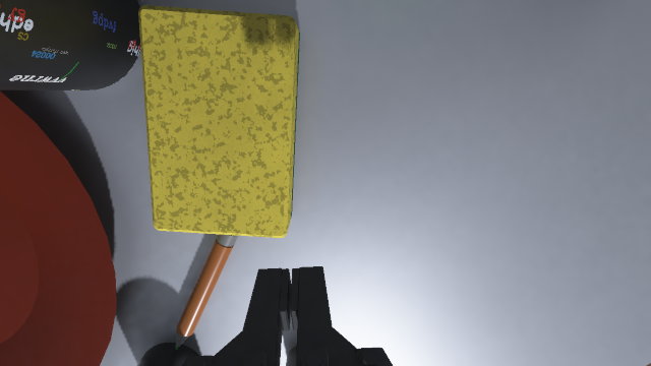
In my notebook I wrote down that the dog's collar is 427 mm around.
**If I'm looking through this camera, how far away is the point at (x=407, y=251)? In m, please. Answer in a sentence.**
The distance from the camera to the point at (x=407, y=251) is 0.202m.

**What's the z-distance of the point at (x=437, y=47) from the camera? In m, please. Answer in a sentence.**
Relative to the camera, the point at (x=437, y=47) sits at a depth of 0.172m.

